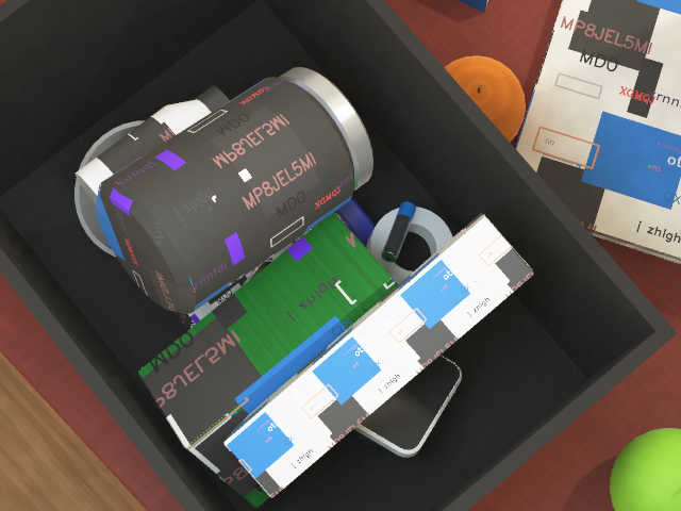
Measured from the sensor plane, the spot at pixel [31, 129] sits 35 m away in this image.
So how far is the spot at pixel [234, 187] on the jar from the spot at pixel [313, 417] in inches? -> approximately 5.1 inches
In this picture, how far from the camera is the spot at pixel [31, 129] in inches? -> About 35 inches, going by the photo. Is 35 m a typo?
